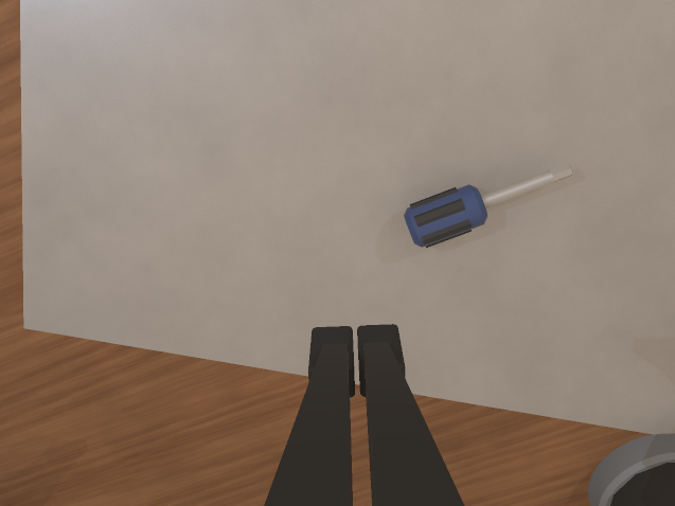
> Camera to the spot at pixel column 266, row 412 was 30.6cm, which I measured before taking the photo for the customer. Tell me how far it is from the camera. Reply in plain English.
The camera is 30.6cm from the spot at pixel column 266, row 412.
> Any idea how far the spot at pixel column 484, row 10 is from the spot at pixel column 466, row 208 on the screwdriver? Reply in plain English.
Straight line: 7.6cm.
